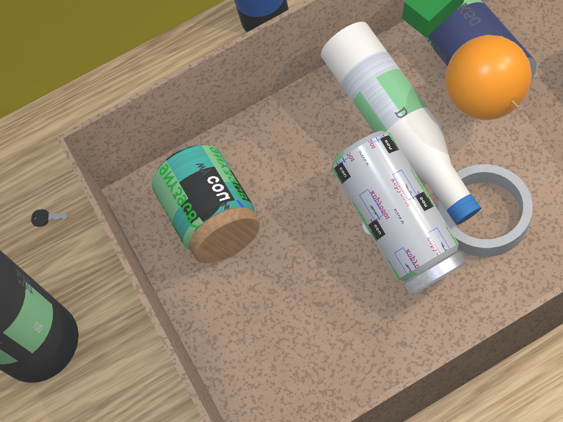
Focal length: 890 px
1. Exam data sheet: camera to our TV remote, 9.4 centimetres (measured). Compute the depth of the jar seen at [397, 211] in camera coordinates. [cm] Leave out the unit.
84.8
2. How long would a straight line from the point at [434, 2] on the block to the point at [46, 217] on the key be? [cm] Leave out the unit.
48.5
